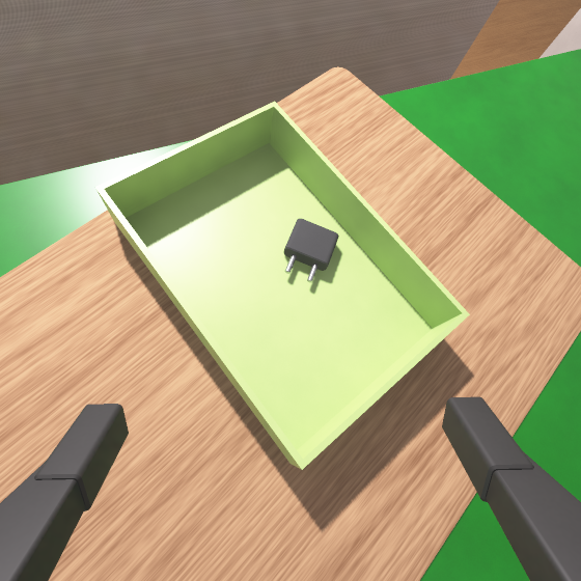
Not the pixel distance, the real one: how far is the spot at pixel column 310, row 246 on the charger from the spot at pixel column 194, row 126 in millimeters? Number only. 636
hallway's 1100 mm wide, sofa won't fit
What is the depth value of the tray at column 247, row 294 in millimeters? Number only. 291
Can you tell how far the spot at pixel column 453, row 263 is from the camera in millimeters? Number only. 334
